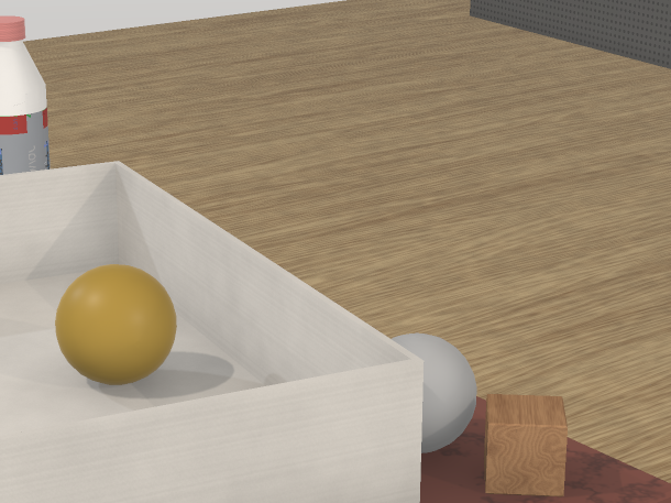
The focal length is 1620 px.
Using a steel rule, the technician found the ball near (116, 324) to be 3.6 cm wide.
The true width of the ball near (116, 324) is 3.6 cm.
